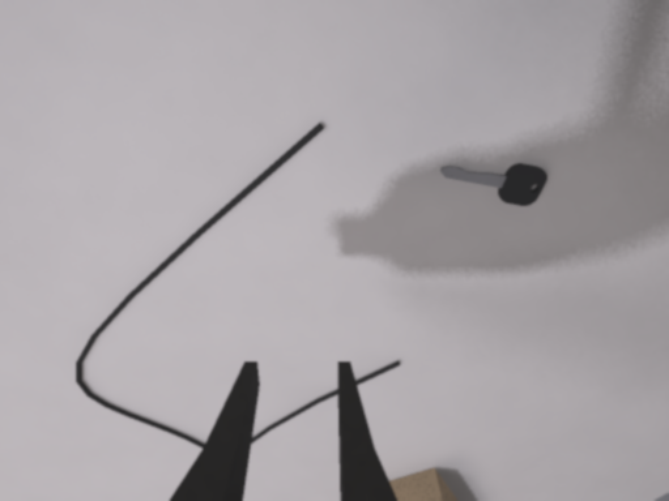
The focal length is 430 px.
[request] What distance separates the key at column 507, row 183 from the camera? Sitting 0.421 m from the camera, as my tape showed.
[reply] 0.421 m.
